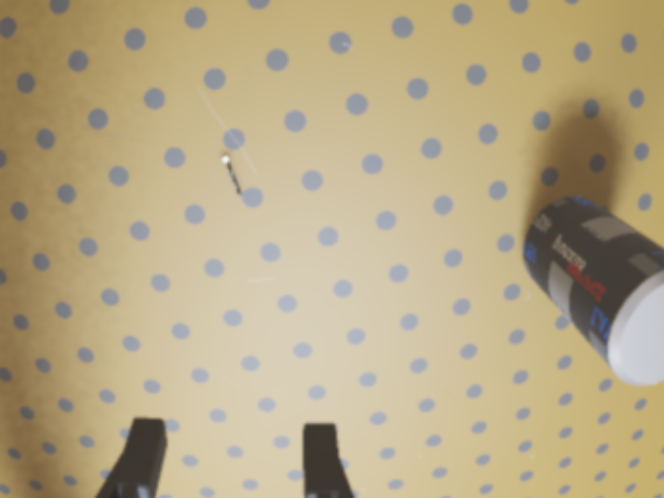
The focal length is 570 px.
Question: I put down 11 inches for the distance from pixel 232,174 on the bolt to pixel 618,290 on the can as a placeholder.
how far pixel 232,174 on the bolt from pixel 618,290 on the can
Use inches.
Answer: Looks like 8.4 inches.

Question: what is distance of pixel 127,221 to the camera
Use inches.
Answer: Close to 12.8 inches.

